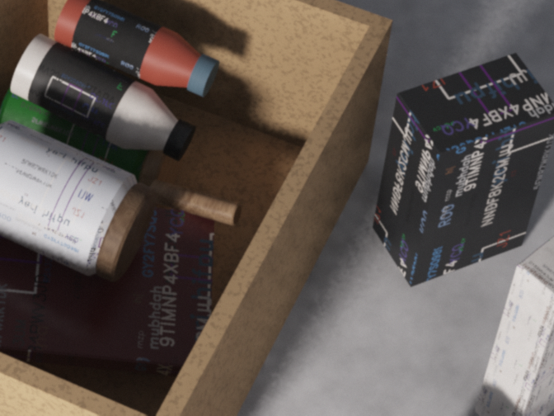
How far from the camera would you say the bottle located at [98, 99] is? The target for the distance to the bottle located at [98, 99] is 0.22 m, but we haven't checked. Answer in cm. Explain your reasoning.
Real size ~ 14.3 cm
Edges: (21, 60), (189, 144)
Apparent size = sqrt((189 - 21)**2 + (144 - 60)**2) = 188 px
Focal length ~ 1880 px
Depth = focal length * real size / apparent size = 1880 * 14.3 / 188 = 143.0 cm
